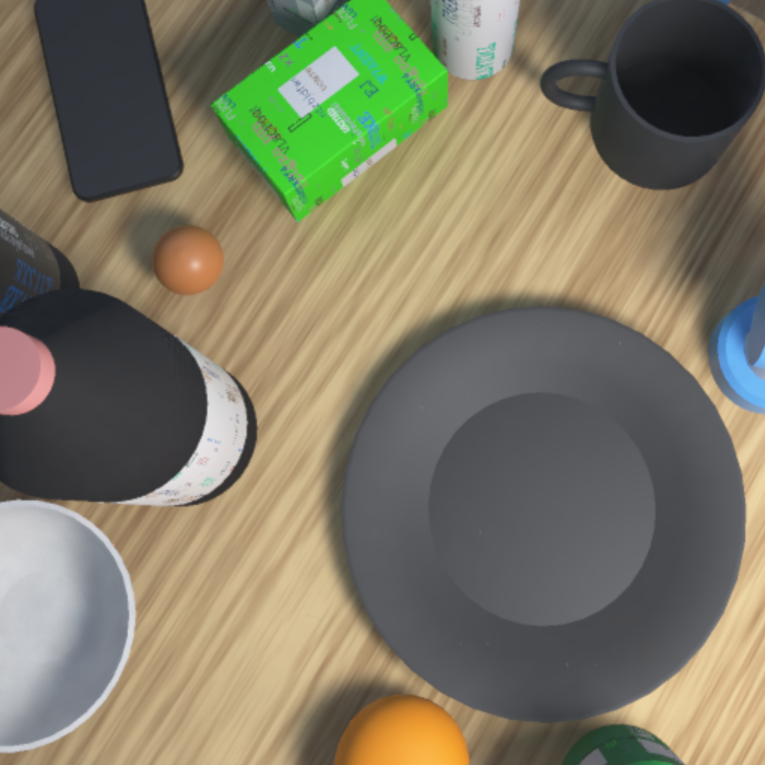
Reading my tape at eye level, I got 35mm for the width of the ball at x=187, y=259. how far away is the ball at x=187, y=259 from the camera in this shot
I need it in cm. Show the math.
Real span = 3.5 cm (given)
Opposite edges: (152, 260), (223, 260)
Span in pixels = 223 − 152 = 71 px
Focal length ≈ 1210 px
Distance = focal length × real span / span in pixels = 1210 × 3.5 / 71 = 59.6 cm
